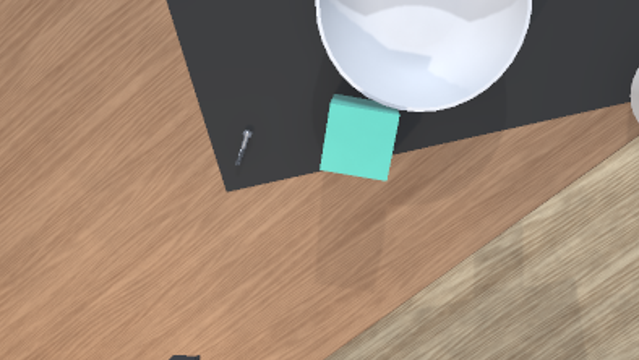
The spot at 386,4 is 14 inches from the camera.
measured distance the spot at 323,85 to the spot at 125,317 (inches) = 11
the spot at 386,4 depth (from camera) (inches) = 14
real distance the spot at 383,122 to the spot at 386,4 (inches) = 4
